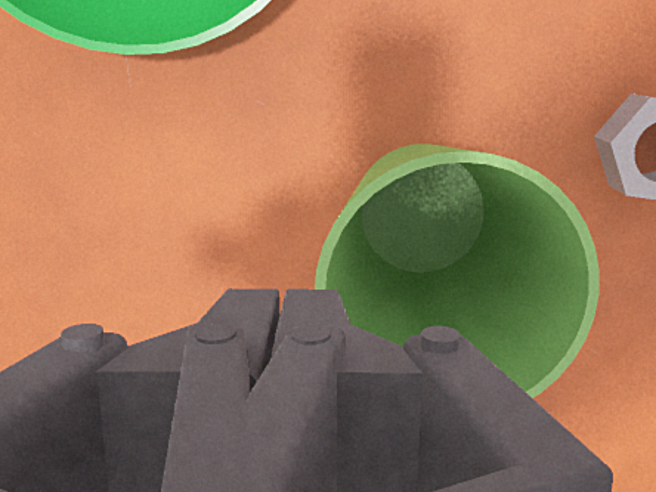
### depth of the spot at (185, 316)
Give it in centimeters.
32.5 cm

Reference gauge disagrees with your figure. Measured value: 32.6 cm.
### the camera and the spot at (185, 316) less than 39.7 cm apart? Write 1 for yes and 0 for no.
1

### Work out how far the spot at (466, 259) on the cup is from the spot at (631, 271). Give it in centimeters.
7.5 cm

